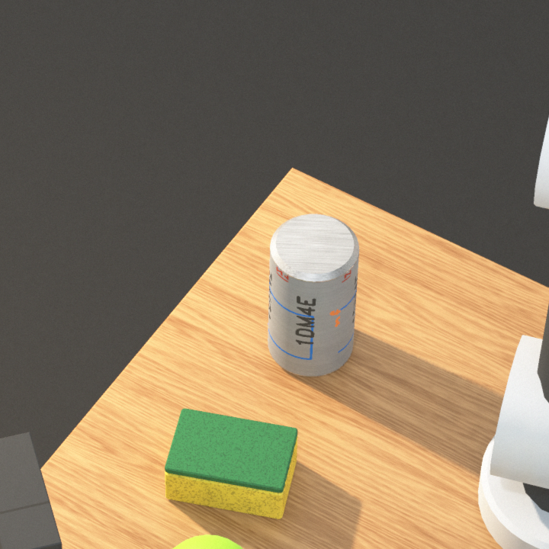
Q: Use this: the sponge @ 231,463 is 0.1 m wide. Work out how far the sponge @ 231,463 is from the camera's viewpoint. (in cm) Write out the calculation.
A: Actual size ~ 10.0 cm (given)
Opposite edges: (169, 452), (292, 474)
Size in the image = sqrt((292 - 169)**2 + (474 - 452)**2) = 125 px
Focal length ~ 2590 px
Depth = focal length * actual size / size in the image = 2590 * 10.0 / 125 = 207.2 cm
